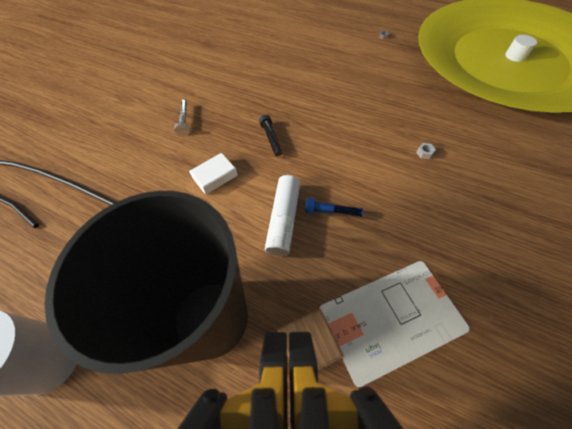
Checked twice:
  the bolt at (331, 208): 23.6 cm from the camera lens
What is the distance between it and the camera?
23.6 cm.

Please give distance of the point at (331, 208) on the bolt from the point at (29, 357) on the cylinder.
I get 20.9 cm.

